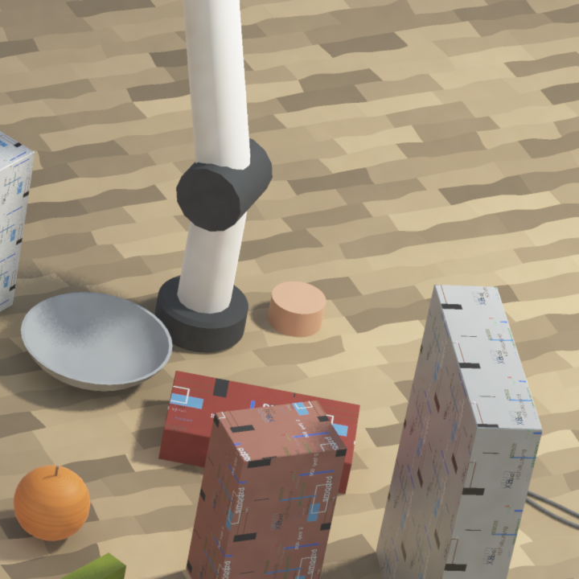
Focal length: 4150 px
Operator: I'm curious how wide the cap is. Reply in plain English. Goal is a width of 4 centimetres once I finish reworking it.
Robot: Around 5 centimetres across.
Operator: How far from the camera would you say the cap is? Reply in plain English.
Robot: Roughly 389 centimetres from the viewpoint.
